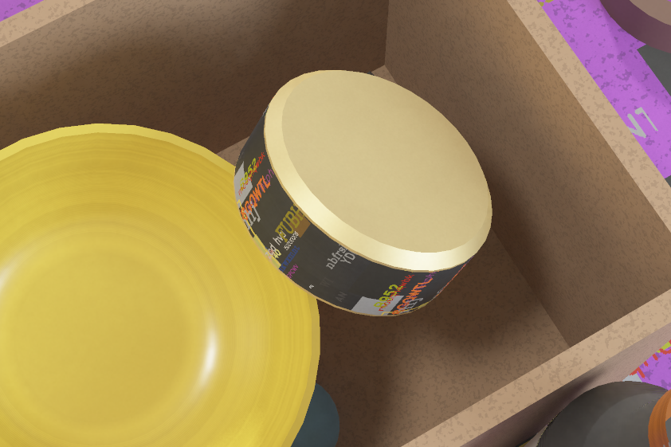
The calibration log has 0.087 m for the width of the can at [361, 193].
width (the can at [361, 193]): 0.087 m
